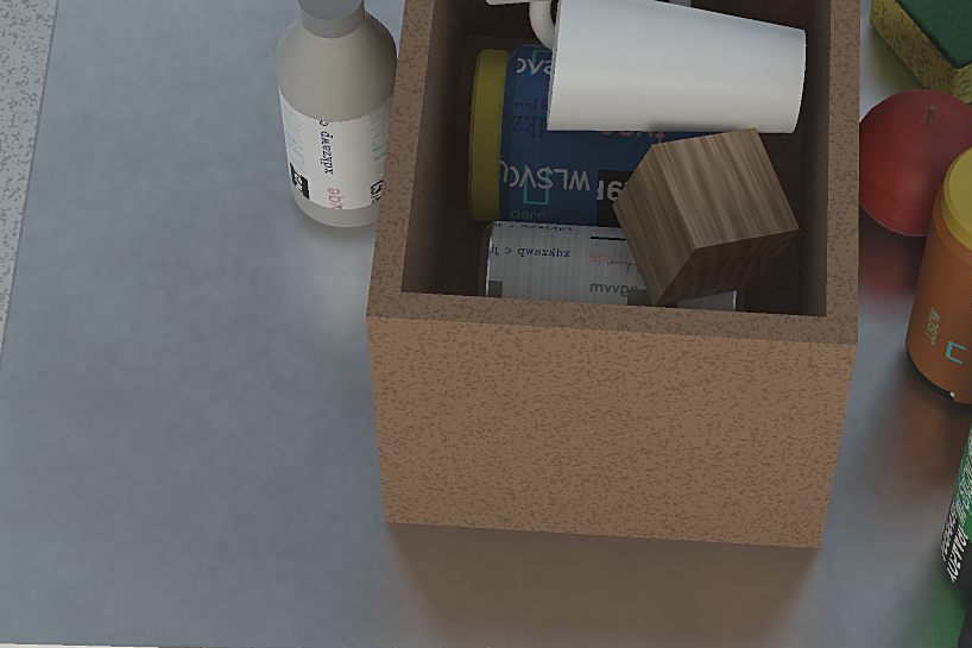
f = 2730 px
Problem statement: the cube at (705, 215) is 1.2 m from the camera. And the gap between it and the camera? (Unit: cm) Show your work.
Distance ~ 120.0 cm (as stated)
Answer: 120.0 cm
